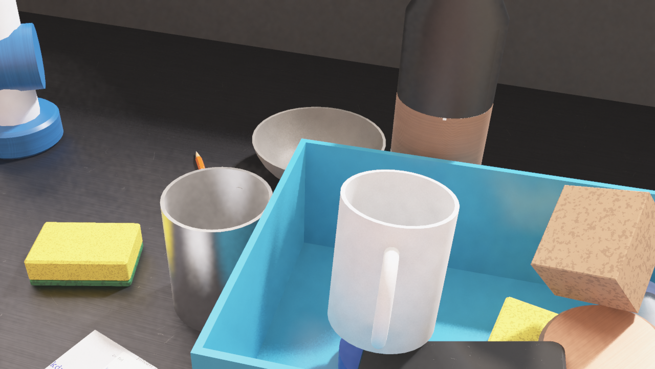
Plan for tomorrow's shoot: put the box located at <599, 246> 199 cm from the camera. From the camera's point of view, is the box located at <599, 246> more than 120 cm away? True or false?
False

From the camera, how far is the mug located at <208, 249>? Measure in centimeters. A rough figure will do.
~51 cm

